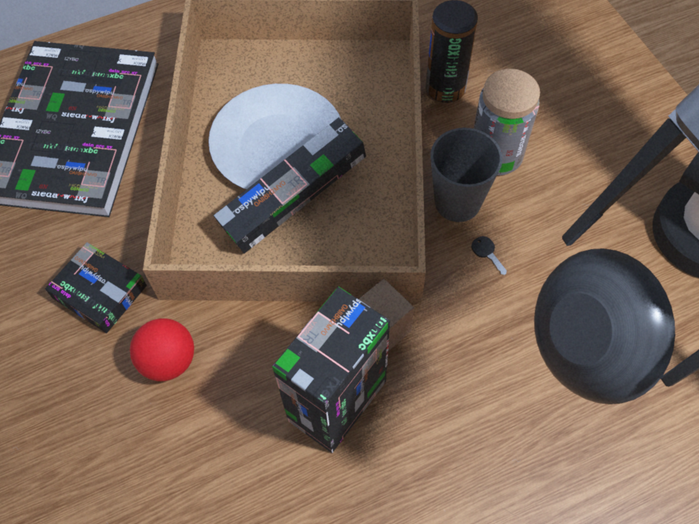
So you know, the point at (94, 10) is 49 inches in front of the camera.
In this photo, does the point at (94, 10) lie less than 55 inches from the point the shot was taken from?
Yes

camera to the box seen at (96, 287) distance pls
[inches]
34 inches

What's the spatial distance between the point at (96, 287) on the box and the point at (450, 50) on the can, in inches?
19 inches

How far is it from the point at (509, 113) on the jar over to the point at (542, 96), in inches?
7 inches

